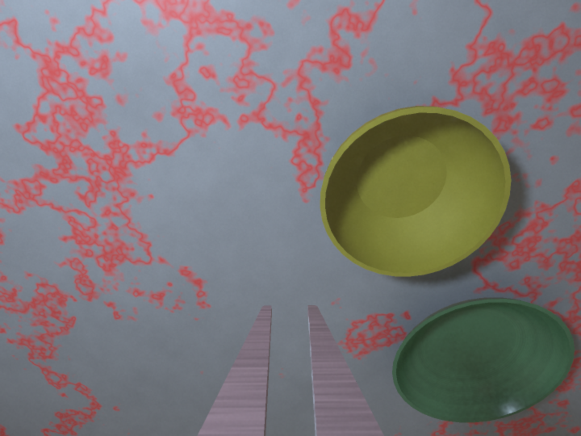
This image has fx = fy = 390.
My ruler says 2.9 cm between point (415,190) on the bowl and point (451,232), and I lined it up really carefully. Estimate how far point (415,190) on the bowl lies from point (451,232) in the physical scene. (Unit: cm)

2.9 cm

